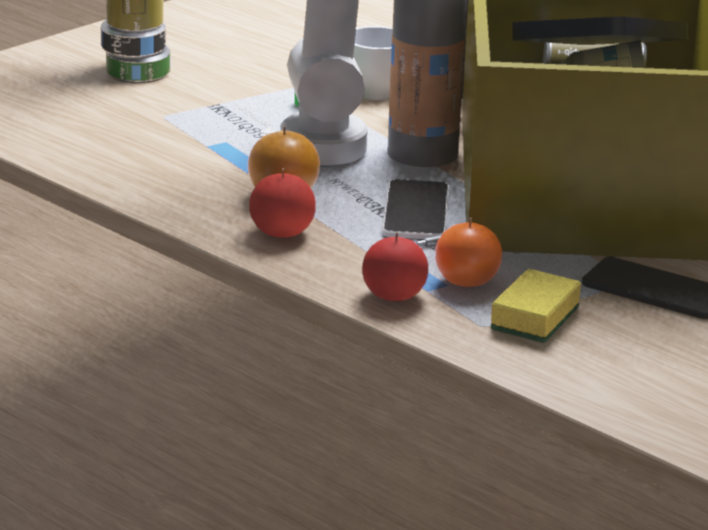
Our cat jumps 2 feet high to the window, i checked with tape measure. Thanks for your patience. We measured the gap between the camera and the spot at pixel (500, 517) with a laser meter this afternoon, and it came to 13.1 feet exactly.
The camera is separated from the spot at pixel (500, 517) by 13.1 feet.
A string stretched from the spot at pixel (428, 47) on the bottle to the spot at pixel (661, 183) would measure 1.5 feet.
